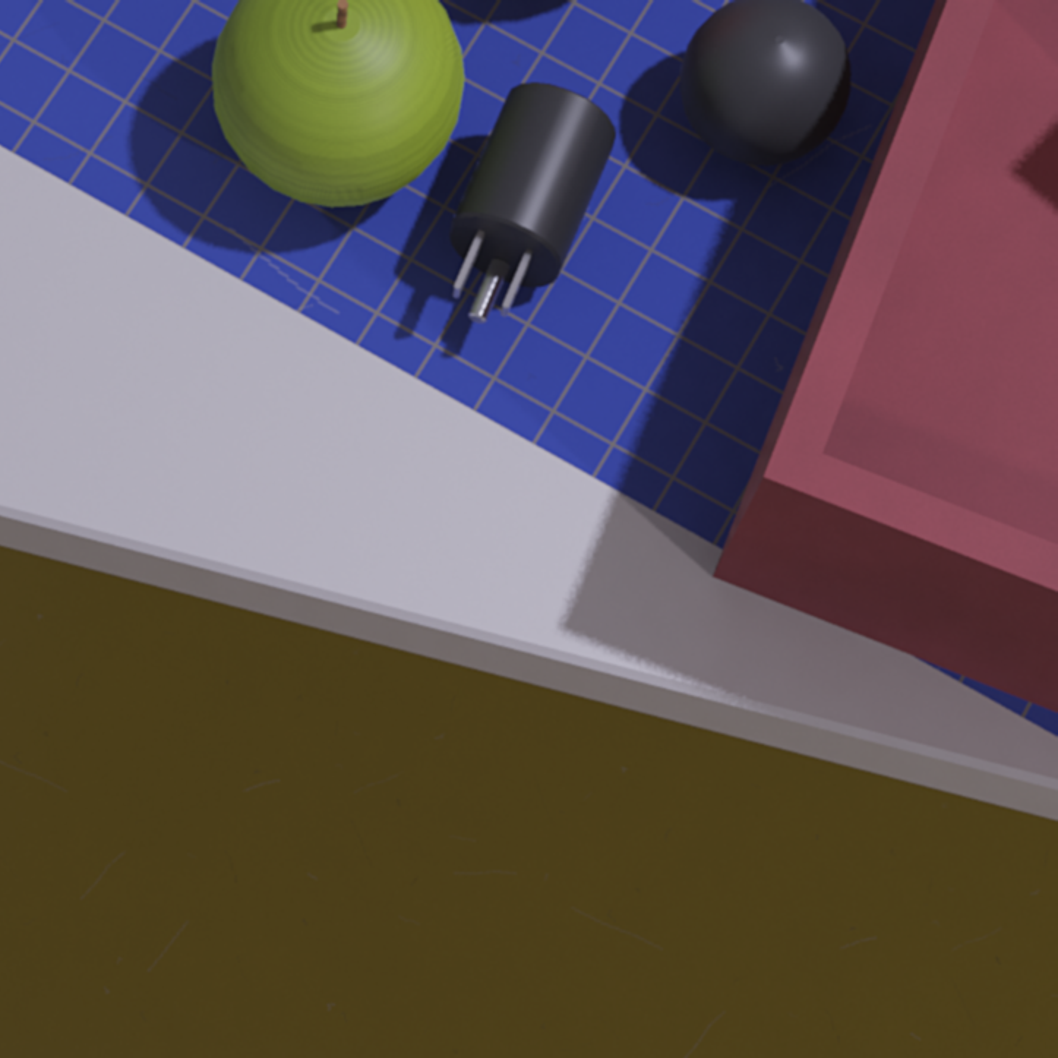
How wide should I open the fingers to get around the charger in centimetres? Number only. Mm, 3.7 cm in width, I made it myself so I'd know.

3.7

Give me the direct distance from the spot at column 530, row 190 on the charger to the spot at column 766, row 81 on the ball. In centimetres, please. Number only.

8.3

